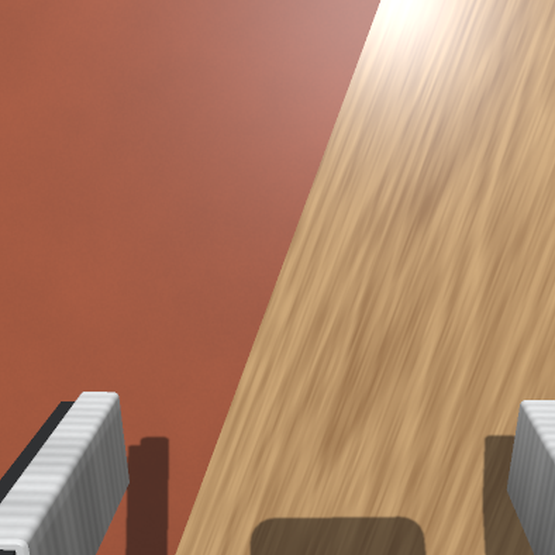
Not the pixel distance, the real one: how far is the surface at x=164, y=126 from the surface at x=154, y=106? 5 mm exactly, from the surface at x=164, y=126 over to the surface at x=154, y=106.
5 mm

